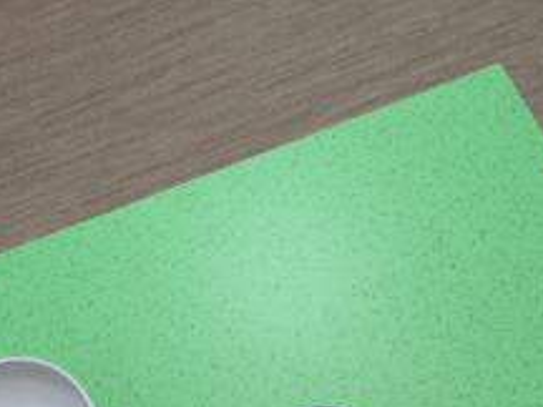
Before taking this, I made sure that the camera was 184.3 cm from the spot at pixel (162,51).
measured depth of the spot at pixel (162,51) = 184.3 cm
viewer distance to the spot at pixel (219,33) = 183.7 cm
